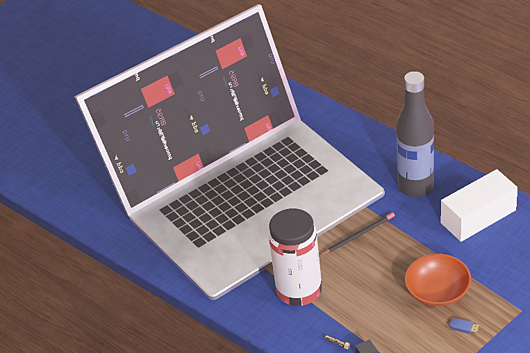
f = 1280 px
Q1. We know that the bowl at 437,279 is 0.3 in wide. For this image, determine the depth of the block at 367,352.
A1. Around 6.2 ft

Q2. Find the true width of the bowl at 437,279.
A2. Roughly 0.3 ft. The 0.3 in figure must have the wrong number or unit.

